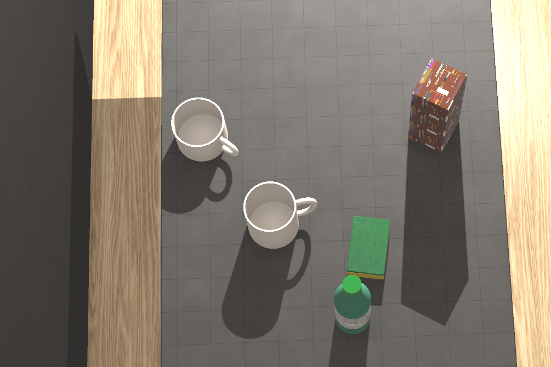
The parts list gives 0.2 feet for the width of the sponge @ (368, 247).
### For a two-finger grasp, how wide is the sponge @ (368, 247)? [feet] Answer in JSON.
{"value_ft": 0.2}

